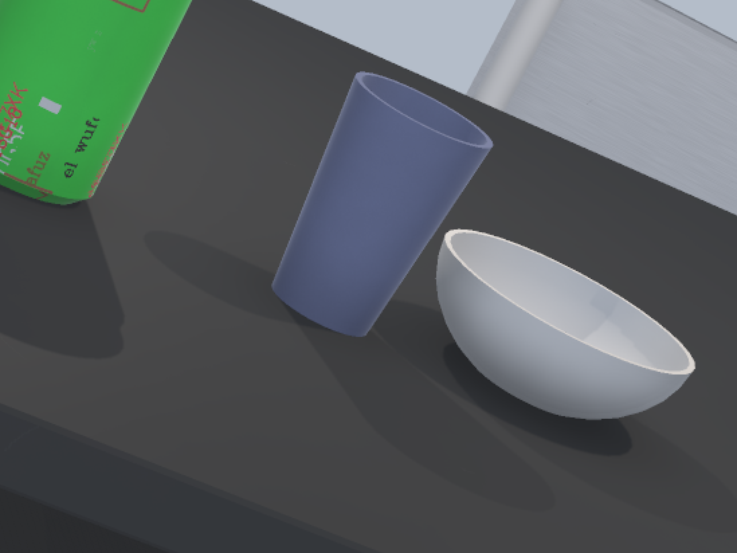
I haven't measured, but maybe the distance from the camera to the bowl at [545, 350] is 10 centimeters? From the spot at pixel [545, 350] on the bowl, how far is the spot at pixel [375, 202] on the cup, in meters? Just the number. 0.1
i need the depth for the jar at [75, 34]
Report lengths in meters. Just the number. 1.51
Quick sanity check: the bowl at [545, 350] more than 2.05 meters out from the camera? No
